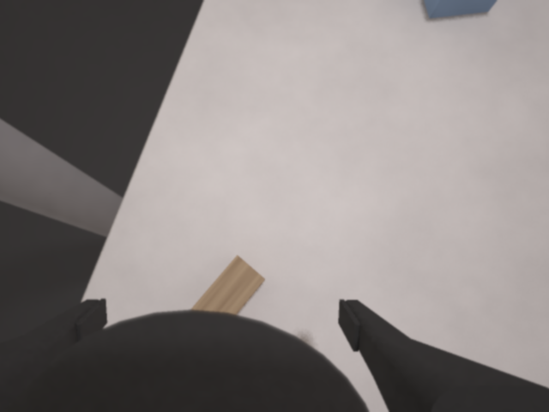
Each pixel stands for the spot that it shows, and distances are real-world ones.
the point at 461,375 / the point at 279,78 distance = 22.7 cm
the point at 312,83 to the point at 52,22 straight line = 154.5 cm
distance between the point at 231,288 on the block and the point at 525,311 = 18.3 cm
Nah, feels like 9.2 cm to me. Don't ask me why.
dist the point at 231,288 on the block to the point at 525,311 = 18.3 cm
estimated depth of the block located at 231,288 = 19.6 cm
